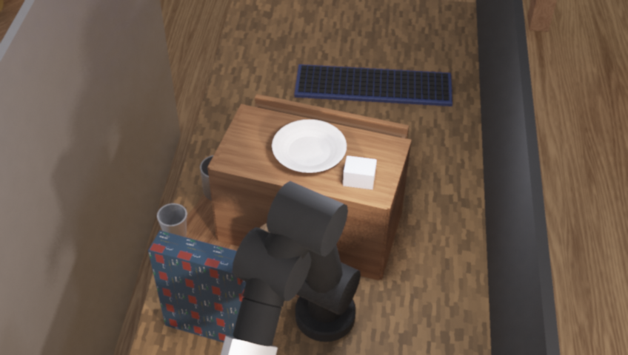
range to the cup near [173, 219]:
2 m
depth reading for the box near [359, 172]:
1.7 m
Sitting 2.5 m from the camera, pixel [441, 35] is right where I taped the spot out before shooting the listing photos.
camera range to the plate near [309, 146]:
1.8 m
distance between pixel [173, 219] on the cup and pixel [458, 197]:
0.7 m
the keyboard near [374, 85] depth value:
2.3 m
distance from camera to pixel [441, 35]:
2.5 m
